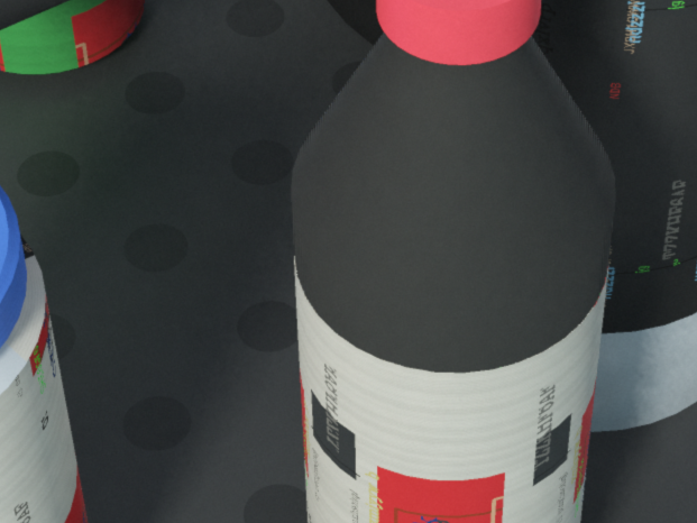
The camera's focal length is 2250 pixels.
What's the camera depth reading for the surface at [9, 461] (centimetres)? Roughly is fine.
46 cm
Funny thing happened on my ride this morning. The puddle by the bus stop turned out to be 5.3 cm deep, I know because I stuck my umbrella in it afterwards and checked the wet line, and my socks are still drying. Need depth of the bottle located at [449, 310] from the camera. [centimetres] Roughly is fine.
43 cm
